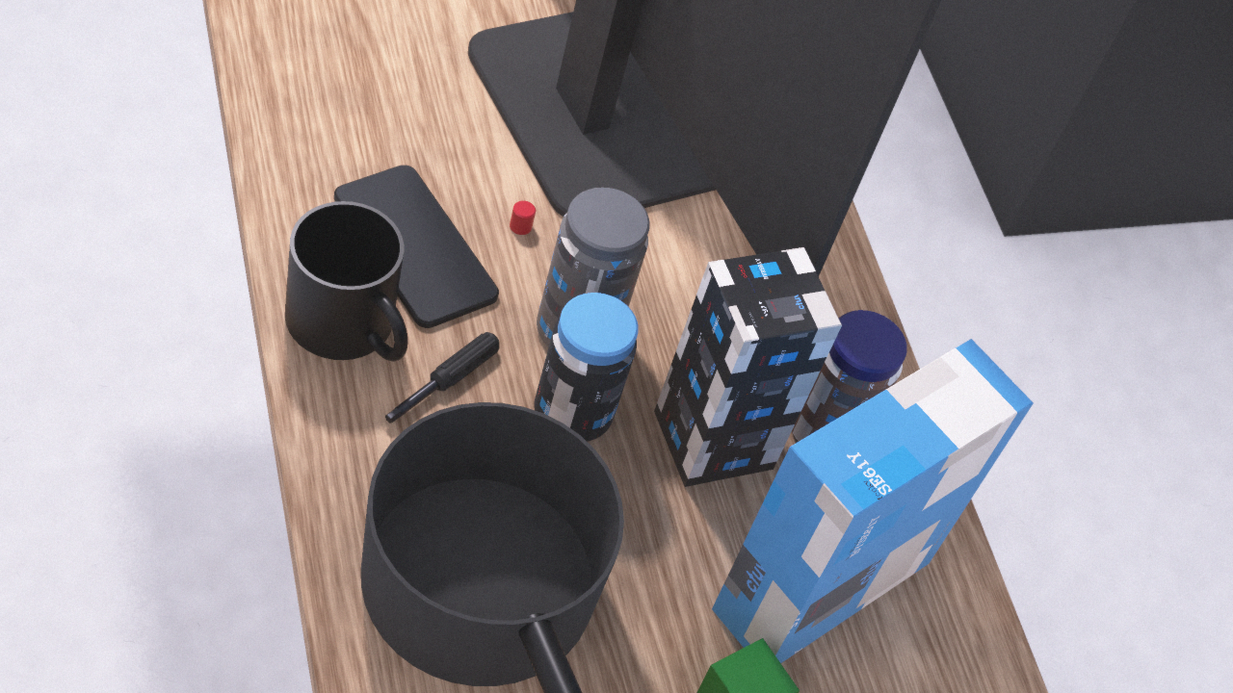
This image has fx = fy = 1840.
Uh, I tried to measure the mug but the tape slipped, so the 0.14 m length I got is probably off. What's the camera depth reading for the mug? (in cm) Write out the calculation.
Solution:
Physical size ≈ 11.7 cm
Edge pixels: (346, 201), (346, 359)
Size in pixels = 359 - 201 = 158 px
Distance from the camera = focal length × physical size / size in pixels = 1840 × 11.7 / 158 = 136.3 cm
